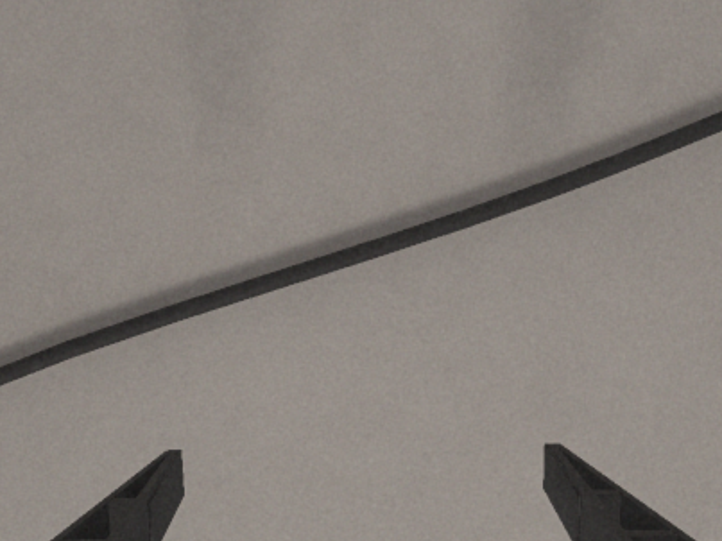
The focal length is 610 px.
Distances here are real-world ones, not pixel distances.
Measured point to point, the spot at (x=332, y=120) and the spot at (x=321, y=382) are 10 cm apart.
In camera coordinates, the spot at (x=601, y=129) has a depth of 21 cm.
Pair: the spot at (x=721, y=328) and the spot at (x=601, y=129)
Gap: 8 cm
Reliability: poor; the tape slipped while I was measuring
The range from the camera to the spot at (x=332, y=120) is 21 cm.
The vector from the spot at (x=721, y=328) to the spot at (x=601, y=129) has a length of 9 cm.
